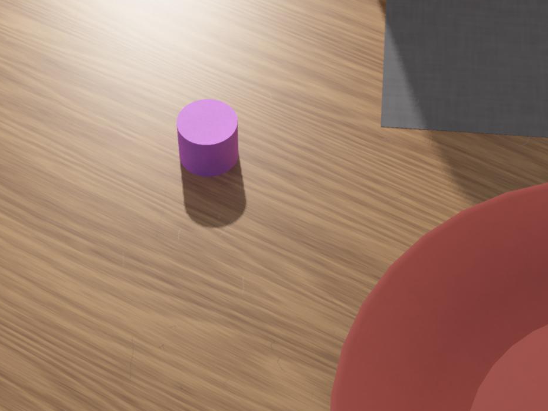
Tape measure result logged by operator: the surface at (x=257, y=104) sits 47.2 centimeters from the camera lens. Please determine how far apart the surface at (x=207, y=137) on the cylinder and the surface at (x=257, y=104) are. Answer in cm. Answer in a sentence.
The 3D distance between the surface at (x=207, y=137) on the cylinder and the surface at (x=257, y=104) comes to 4 cm.
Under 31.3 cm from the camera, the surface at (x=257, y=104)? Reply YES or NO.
NO
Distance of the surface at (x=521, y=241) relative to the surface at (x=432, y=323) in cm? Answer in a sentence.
The surface at (x=432, y=323) and the surface at (x=521, y=241) are 4.4 cm apart.
